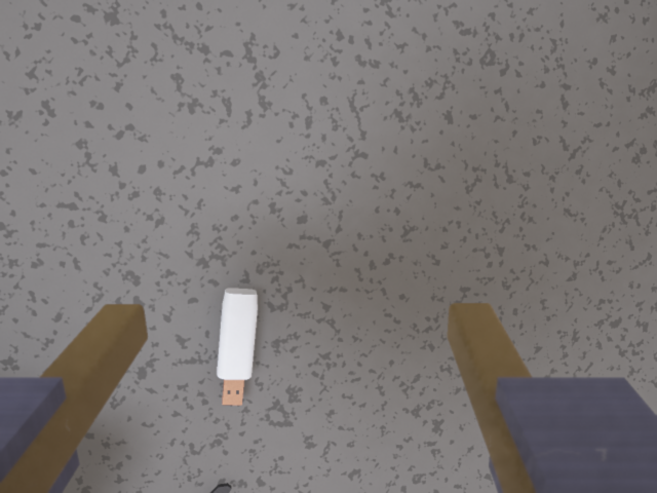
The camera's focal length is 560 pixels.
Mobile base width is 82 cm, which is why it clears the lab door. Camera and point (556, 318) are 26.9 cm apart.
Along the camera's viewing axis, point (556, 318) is 26.9 cm out.
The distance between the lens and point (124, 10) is 20.8 cm.
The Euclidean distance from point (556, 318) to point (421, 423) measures 8.2 cm.
